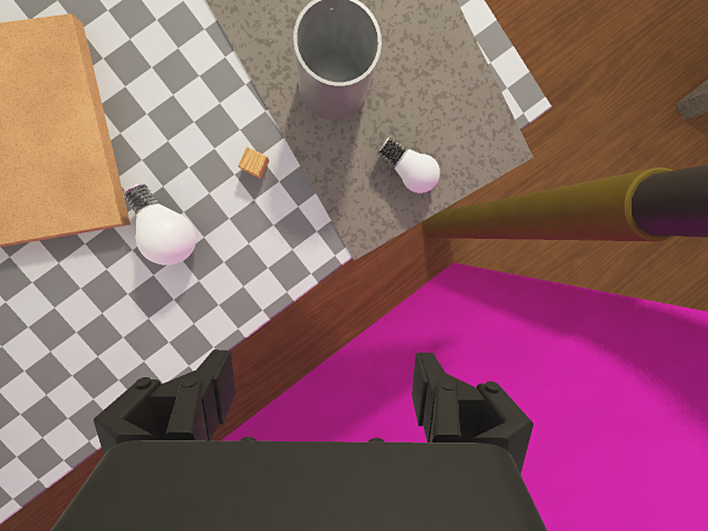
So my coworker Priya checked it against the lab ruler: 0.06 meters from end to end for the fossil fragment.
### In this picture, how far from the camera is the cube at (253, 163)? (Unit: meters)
0.41 meters

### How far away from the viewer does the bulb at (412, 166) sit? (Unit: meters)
0.41 meters

